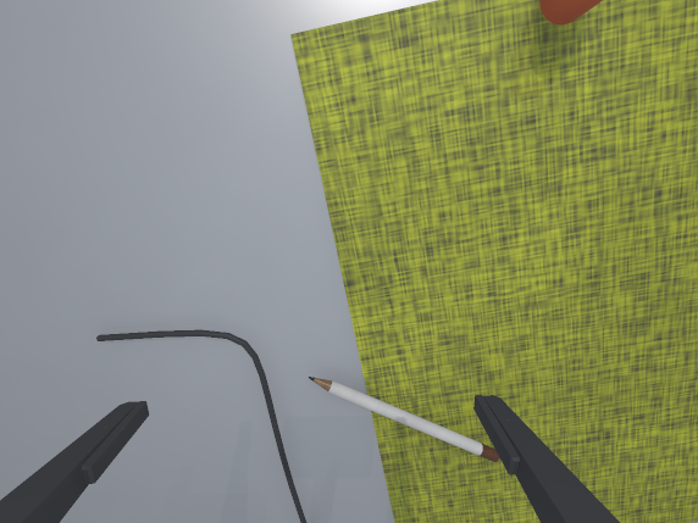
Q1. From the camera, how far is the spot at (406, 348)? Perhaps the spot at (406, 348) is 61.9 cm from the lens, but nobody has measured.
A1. 20.5 cm.

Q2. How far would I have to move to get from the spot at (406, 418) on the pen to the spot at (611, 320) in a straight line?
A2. 13.9 cm.

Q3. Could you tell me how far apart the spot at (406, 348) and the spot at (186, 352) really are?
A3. 14 cm.

